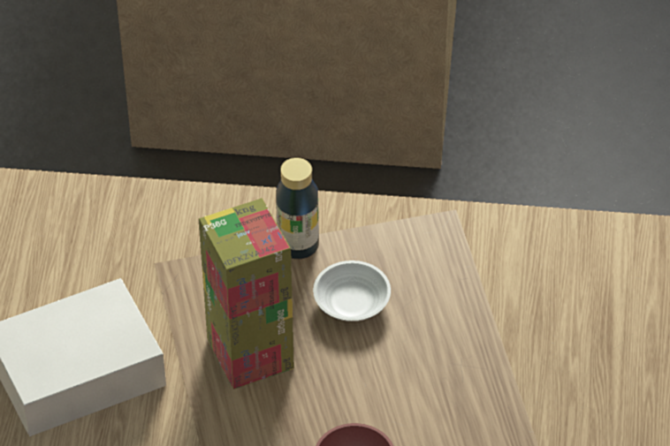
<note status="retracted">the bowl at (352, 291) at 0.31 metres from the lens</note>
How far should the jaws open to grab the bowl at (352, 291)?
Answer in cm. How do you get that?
Distance: about 251.7 cm
Opposite edges: (314, 291), (390, 291)
Apparent span = 390 - 314 = 76 px
Focal length: about 2520 px
Actual span = distance * apparent span / focal length = 251.7 * 76 / 2520 = 7.6 cm
